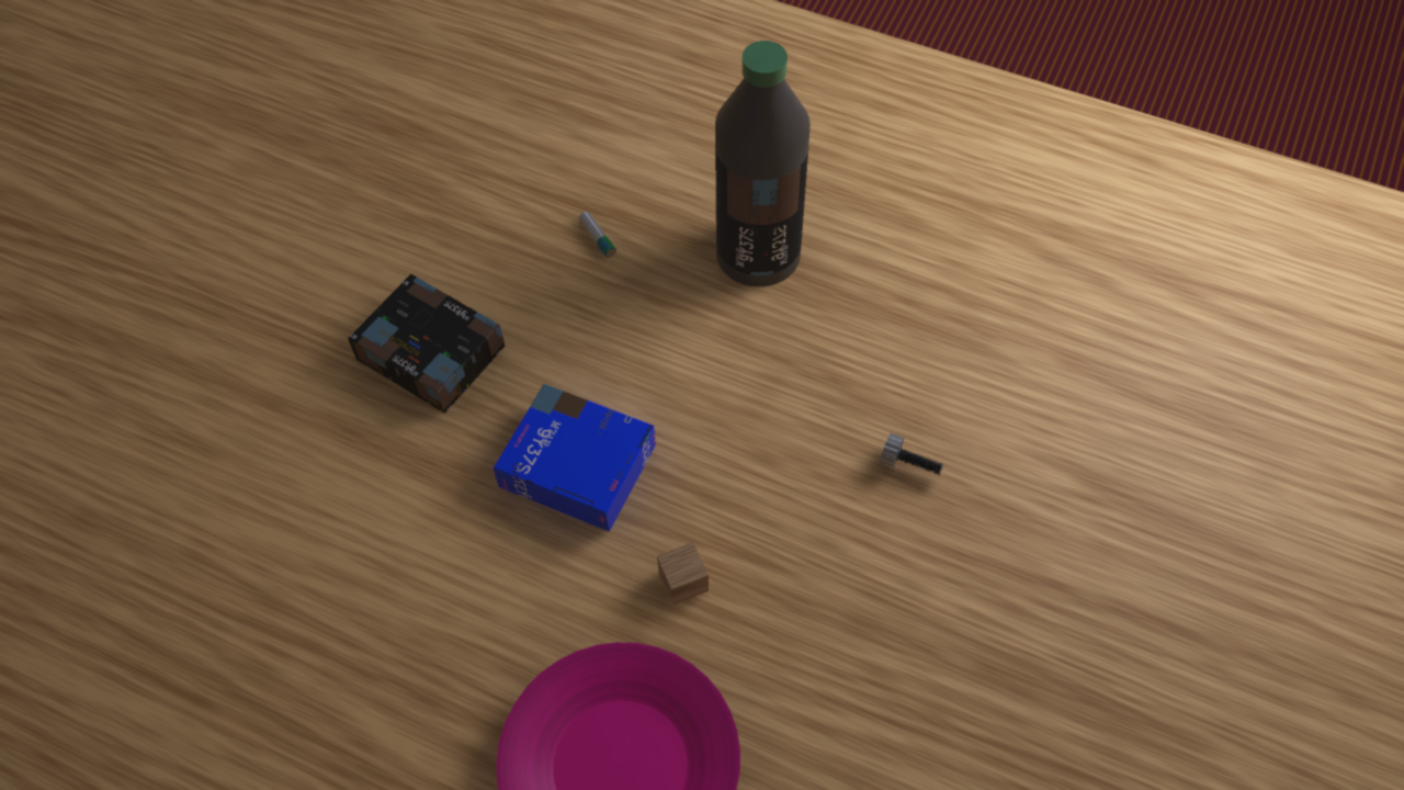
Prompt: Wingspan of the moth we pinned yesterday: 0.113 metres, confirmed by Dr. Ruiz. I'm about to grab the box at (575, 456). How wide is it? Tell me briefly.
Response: It's about 0.094 metres across.

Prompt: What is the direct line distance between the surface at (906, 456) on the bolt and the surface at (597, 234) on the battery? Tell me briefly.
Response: Approximately 0.306 metres.

